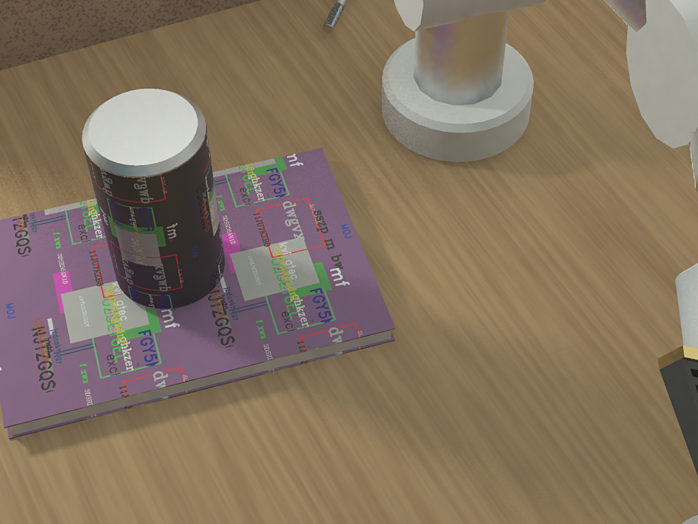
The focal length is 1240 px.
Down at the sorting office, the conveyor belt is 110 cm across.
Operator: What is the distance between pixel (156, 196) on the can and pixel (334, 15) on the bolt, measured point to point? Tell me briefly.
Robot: Around 30.7 cm, point to point.
